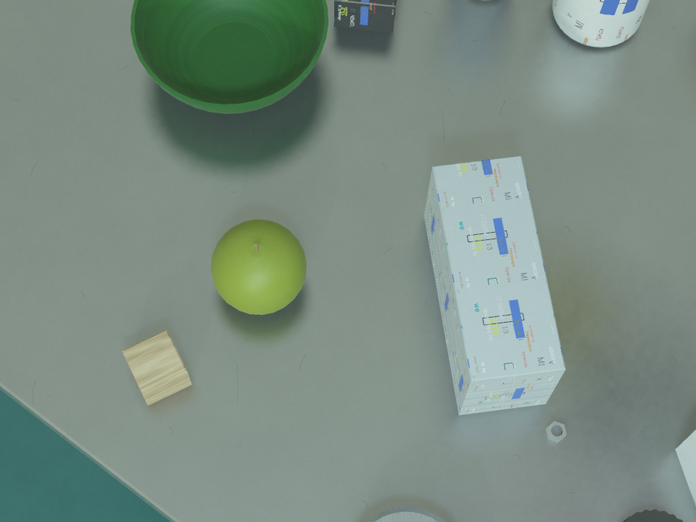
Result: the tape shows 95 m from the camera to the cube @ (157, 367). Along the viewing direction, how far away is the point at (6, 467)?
174.2 cm.
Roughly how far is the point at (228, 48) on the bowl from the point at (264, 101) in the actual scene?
9.8 cm.
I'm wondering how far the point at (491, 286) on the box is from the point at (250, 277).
17.1 cm.
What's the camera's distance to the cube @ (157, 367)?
That 95 m doesn't fit this picture. I'd estimate 95.1 cm.
